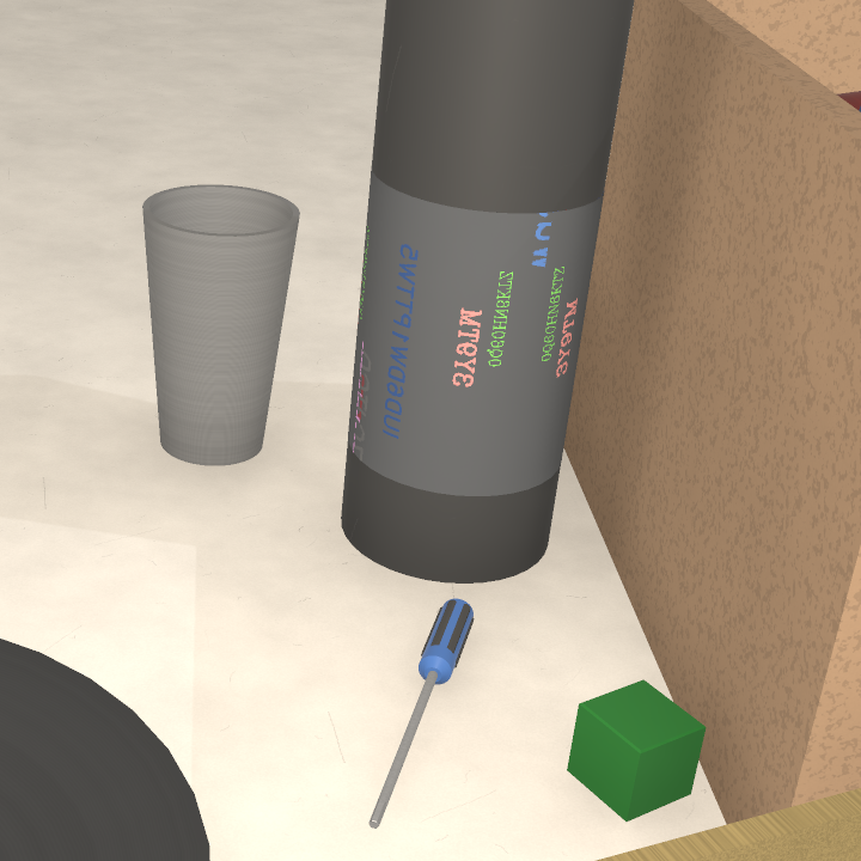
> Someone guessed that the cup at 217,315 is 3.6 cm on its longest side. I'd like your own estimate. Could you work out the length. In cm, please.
12.4 cm
